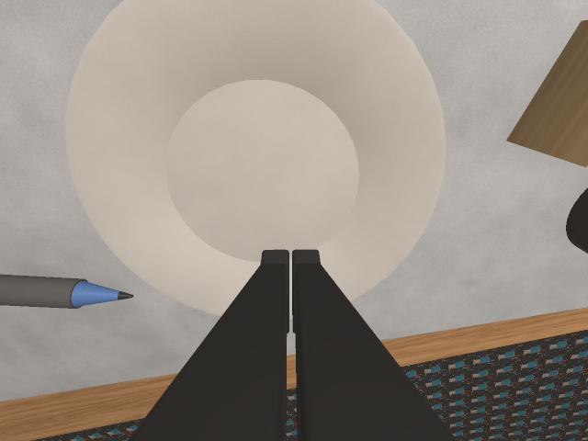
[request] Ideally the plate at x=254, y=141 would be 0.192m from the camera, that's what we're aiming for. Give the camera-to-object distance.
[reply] About 0.142m from the camera.
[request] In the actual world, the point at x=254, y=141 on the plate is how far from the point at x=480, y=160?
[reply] They're about 0.124m apart.
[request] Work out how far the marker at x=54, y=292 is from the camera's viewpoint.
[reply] It's roughly 0.169m from the lens.
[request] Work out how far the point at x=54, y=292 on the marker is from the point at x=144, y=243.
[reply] That's roughly 0.068m.
